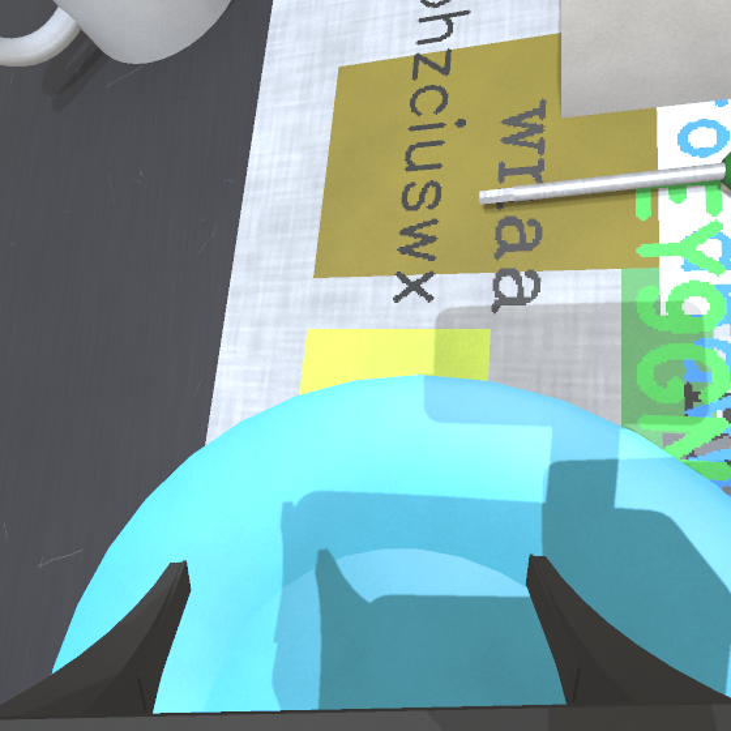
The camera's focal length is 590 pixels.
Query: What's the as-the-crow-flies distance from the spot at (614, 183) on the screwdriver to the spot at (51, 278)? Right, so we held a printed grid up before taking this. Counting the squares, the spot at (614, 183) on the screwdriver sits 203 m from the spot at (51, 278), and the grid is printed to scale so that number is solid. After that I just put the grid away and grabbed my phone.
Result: That 203 m doesn't fit this picture. I'd estimate 203 mm.
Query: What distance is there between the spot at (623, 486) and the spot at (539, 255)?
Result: about 69 mm
